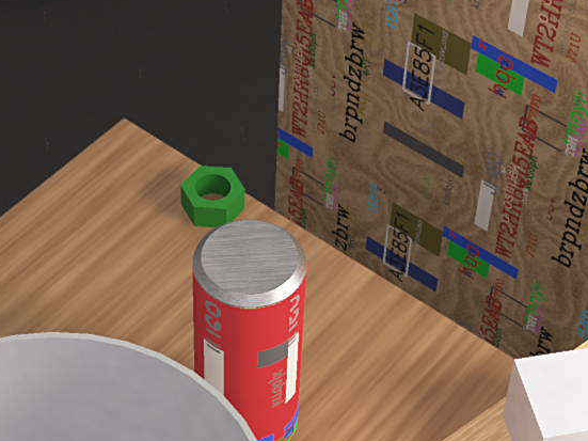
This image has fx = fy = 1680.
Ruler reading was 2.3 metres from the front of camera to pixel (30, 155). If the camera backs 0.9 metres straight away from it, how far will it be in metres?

Going by the figure you gave, it's 3.2 metres.

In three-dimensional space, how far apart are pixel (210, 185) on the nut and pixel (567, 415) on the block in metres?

I get 0.333 metres.

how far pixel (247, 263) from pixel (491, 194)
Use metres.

Straight line: 0.475 metres.

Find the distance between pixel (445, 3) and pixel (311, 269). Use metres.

0.254 metres

